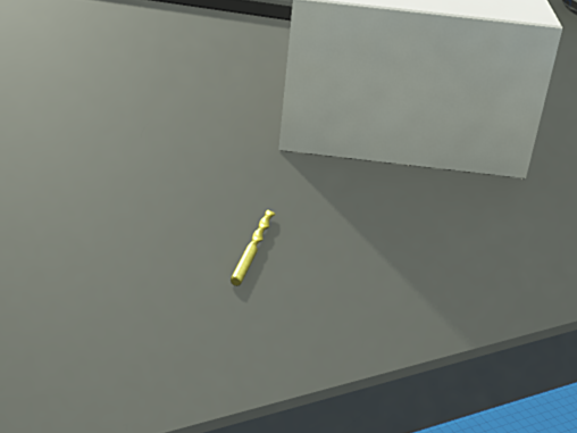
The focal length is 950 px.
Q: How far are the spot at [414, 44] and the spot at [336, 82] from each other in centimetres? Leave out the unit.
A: 3.6
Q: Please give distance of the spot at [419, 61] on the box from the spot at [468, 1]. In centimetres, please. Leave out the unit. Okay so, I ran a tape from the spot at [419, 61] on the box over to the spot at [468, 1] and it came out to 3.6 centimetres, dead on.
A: 3.6
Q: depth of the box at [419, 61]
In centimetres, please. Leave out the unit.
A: 40.6
